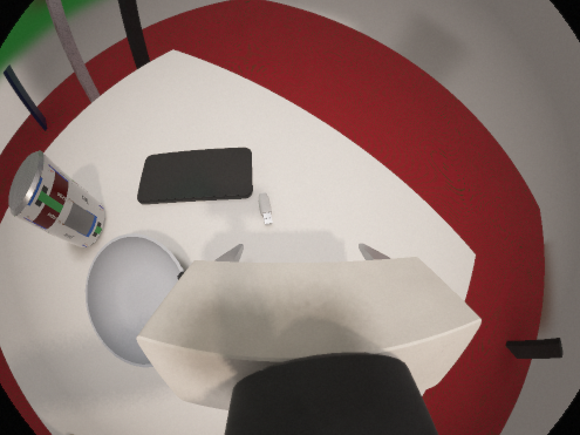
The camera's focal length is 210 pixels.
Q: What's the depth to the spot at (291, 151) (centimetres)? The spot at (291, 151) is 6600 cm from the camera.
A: I think there's been a mix-up: it looks like 26.3 cm, not 6600 cm.
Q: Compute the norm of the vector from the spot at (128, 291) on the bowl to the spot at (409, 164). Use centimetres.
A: 197.5 cm
